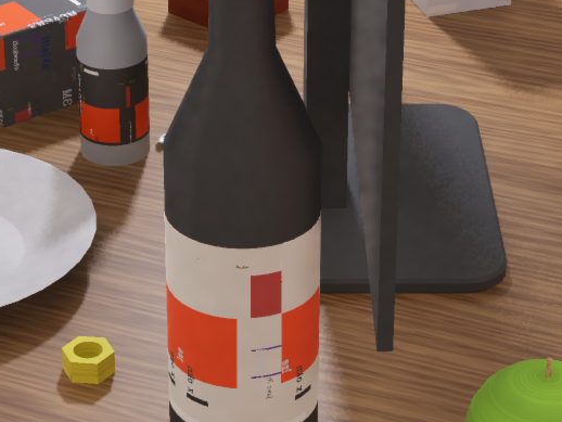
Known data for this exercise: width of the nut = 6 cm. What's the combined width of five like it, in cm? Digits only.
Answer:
30
